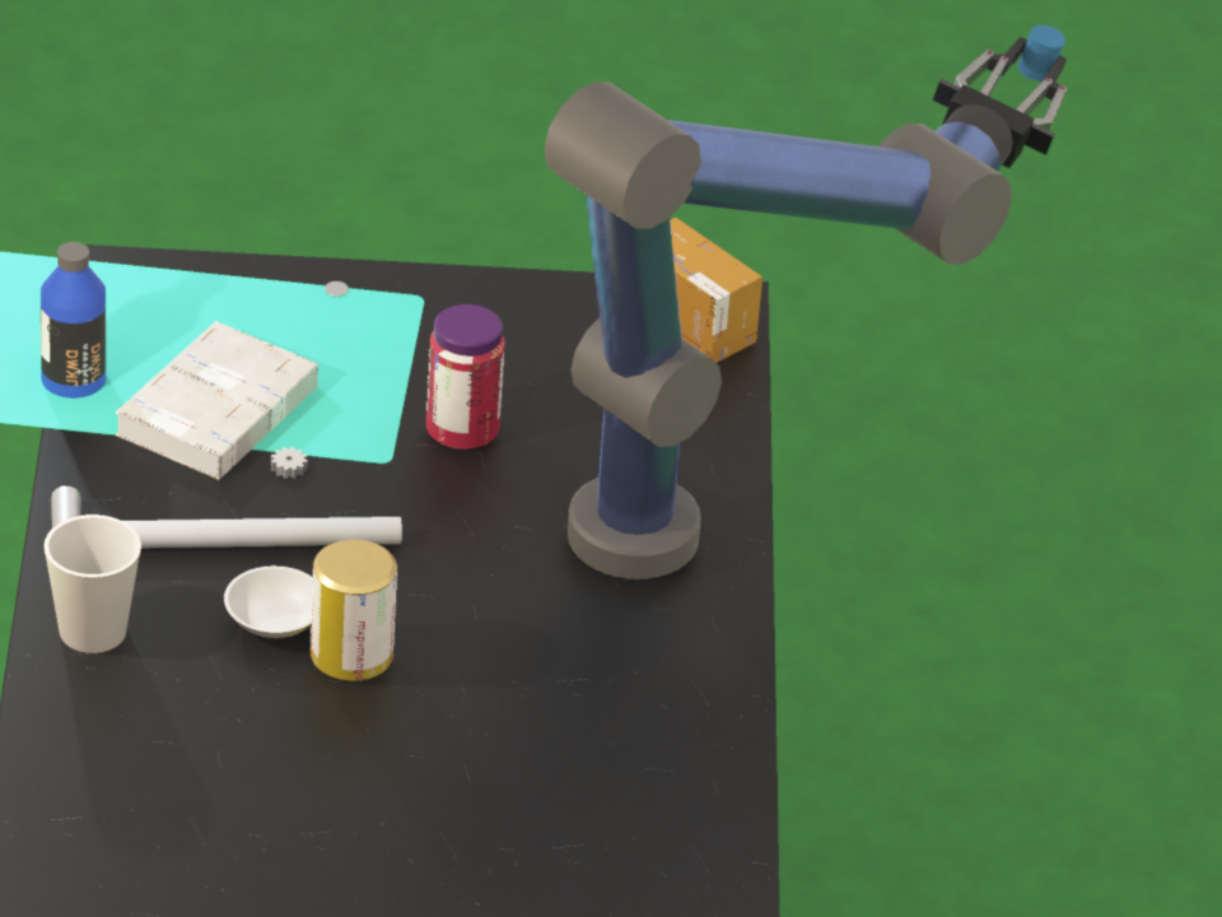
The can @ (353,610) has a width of 7 cm.
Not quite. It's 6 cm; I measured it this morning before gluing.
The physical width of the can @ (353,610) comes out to 6 cm.
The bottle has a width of 5 cm.
